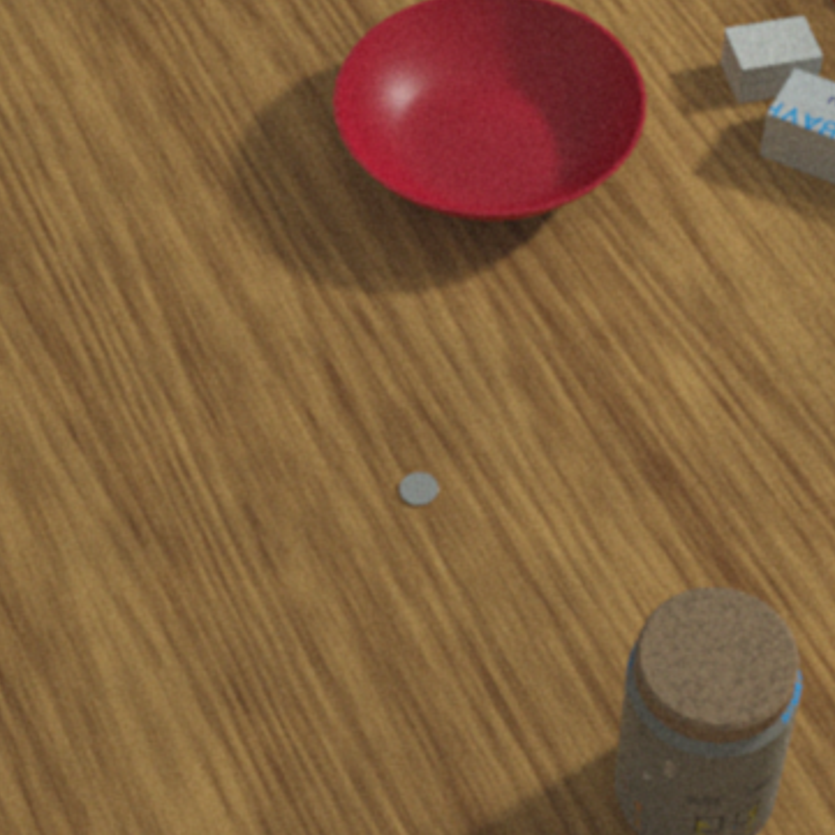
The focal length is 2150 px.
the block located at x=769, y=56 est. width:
0.06 meters
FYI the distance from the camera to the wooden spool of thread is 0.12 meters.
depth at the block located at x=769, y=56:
1.27 meters
